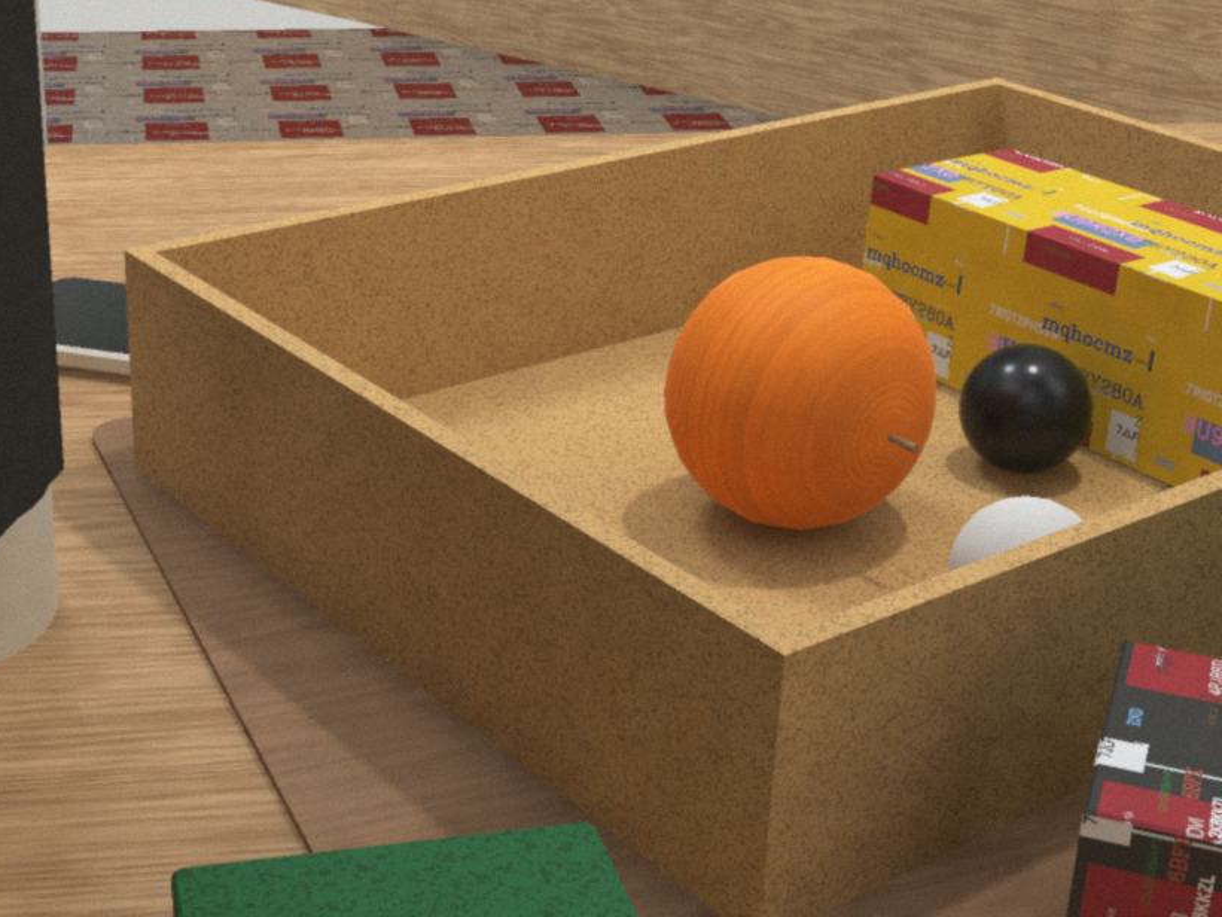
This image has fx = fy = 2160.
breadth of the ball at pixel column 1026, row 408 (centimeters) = 4.2
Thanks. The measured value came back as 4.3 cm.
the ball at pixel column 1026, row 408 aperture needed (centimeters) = 4.3
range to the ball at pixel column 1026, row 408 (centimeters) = 71.1
